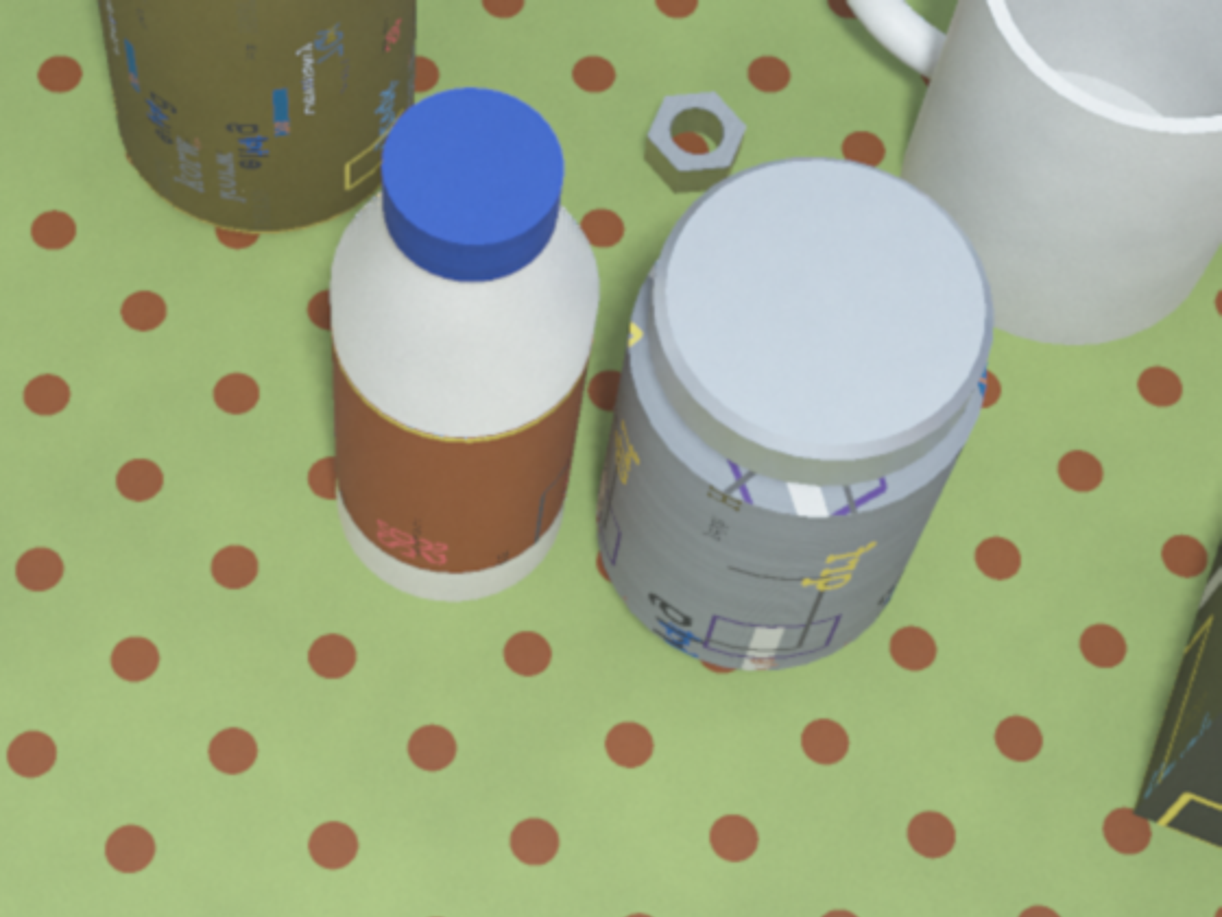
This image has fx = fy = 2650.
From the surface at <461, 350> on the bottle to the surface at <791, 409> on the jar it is 5.7 cm.
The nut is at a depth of 59.4 cm.
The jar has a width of 6.3 cm.
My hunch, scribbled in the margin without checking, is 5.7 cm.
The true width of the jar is 6.3 cm.
